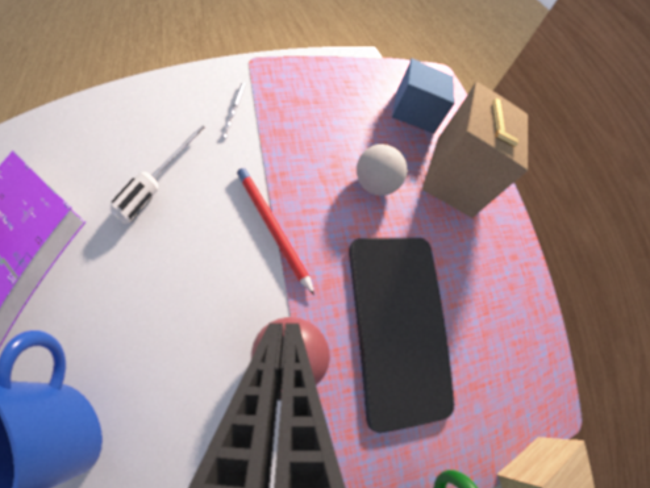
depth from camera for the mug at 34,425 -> ~107 mm
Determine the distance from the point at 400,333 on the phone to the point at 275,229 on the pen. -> ~121 mm
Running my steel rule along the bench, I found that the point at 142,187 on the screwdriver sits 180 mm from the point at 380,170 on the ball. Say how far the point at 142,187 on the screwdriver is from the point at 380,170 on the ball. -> 180 mm
